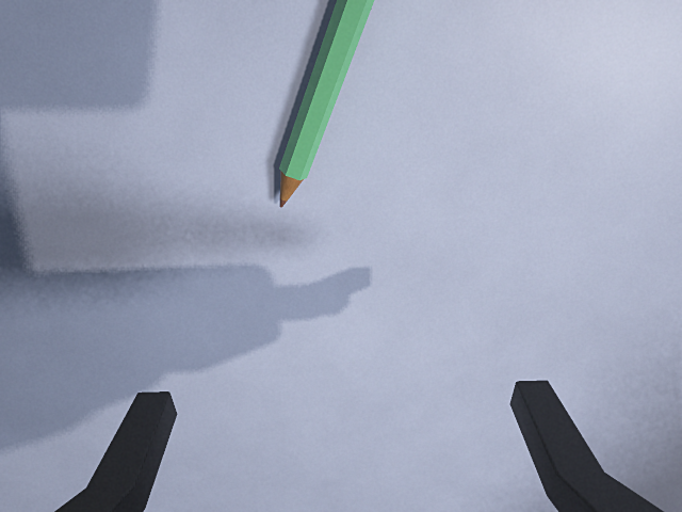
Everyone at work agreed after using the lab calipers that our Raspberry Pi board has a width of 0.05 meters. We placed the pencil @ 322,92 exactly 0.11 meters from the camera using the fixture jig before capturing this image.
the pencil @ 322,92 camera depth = 0.11 meters
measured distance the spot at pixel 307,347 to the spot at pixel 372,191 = 0.063 meters
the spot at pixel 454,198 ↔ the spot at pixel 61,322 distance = 0.133 meters
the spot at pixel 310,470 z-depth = 0.201 meters
